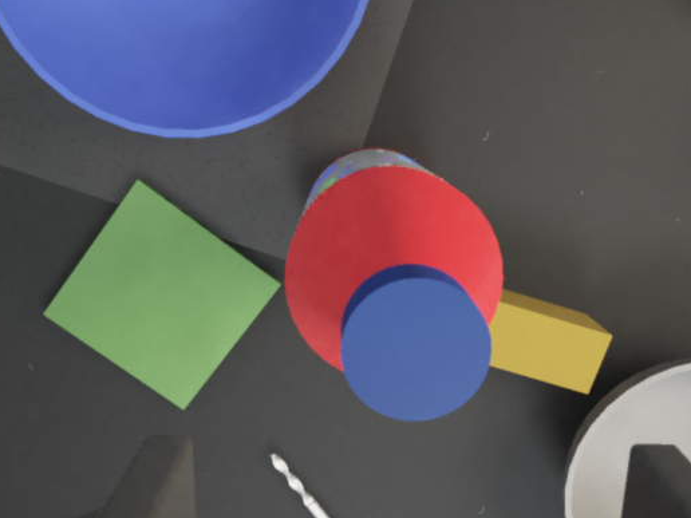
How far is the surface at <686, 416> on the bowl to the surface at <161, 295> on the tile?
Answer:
27 cm
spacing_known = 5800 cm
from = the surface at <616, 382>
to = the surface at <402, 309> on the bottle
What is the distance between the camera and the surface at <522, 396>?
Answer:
33.8 cm
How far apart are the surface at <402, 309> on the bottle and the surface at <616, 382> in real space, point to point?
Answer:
It looks closer to 24.8 cm, so I'd double-check that 5800 cm.
